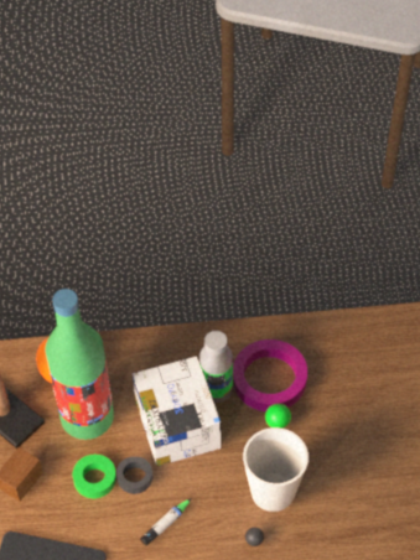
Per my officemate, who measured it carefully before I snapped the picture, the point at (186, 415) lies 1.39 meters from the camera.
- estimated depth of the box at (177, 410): 1.39 meters
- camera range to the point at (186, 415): 1.39 meters
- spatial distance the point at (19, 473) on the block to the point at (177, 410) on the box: 0.18 meters
